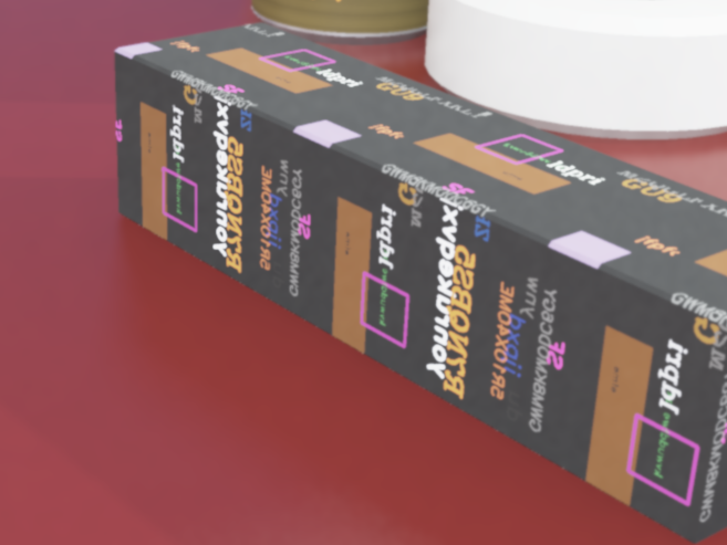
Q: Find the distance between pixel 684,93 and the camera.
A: Seen from the camera, pixel 684,93 lies at a depth of 44.2 cm.
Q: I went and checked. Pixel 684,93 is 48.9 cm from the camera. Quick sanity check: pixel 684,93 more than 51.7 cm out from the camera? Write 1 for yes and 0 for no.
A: 0
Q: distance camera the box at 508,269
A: The range from the camera to the box at 508,269 is 31 cm.
